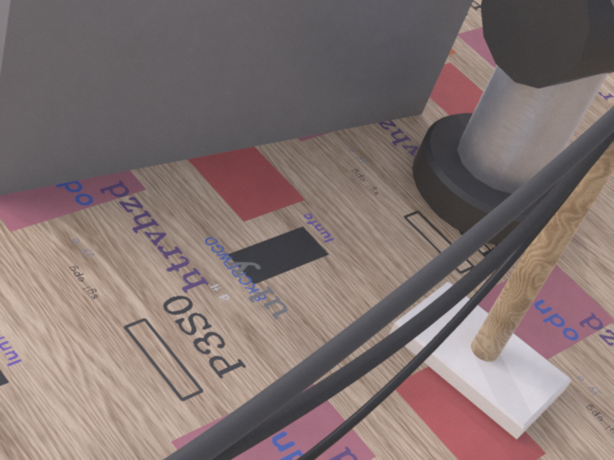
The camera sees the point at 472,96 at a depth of 106 cm.
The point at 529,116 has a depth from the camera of 86.1 cm.
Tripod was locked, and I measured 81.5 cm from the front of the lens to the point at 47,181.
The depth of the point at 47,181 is 81.5 cm.
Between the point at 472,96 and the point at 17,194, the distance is 44.7 cm.
